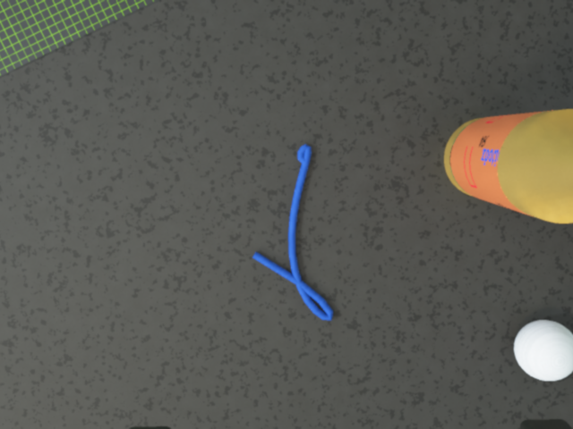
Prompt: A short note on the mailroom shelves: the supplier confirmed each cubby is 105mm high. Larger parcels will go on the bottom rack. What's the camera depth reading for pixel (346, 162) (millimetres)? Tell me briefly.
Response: Estimated at 388mm.

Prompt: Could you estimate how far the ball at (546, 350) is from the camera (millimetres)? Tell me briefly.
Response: 366mm, roughly.

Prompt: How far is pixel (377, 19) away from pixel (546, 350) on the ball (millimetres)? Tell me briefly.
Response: Approximately 240mm.

